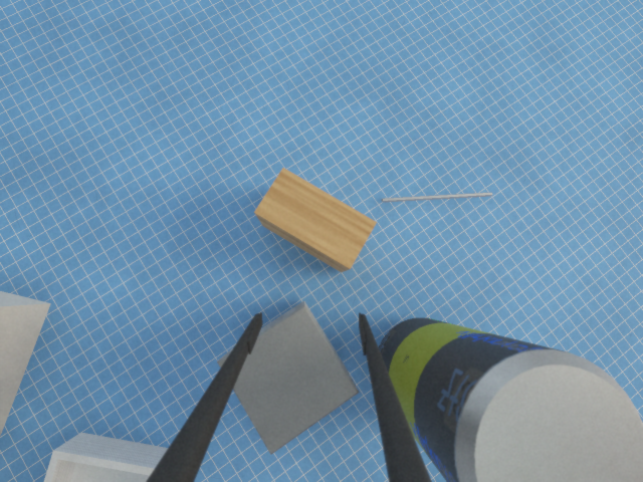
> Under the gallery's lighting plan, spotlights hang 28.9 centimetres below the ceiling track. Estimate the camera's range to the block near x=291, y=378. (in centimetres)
16.1 centimetres.
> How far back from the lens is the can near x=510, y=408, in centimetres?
9.9 centimetres.
